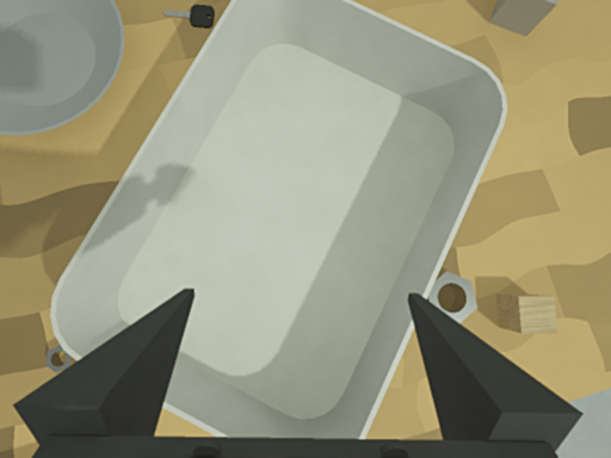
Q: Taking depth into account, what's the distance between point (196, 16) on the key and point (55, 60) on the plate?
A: 139 millimetres
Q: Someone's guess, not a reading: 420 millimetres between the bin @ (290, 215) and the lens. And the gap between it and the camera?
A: 293 millimetres
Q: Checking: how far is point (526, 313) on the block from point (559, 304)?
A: 59 millimetres
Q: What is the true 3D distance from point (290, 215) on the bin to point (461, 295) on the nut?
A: 164 millimetres
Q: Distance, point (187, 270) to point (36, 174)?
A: 166 millimetres
